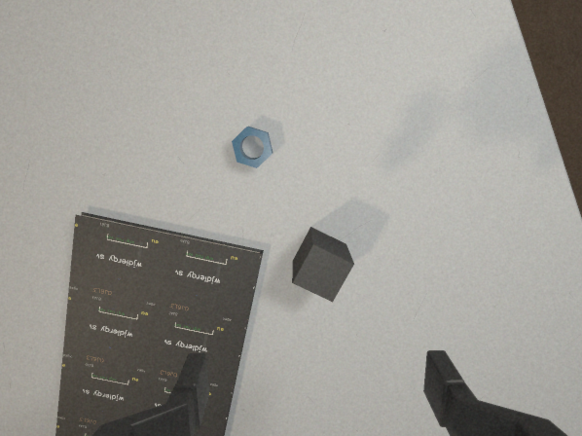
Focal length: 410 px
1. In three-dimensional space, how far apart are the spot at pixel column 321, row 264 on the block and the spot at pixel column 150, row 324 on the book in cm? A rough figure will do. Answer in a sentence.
The straight-line distance between the spot at pixel column 321, row 264 on the block and the spot at pixel column 150, row 324 on the book is 15cm.
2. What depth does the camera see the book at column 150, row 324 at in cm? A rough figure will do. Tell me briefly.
The depth of the book at column 150, row 324 is 32cm.
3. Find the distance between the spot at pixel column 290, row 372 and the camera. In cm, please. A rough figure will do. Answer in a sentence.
The camera sees the spot at pixel column 290, row 372 at a depth of 34cm.
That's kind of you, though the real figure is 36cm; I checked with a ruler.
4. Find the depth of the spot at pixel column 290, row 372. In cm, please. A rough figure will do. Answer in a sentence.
Seen from the camera, the spot at pixel column 290, row 372 lies at a depth of 36cm.
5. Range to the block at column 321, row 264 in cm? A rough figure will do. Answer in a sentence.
The distance from the camera to the block at column 321, row 264 is 29cm.
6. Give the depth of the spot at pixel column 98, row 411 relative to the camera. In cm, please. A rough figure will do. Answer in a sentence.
The distance from the camera to the spot at pixel column 98, row 411 is 36cm.
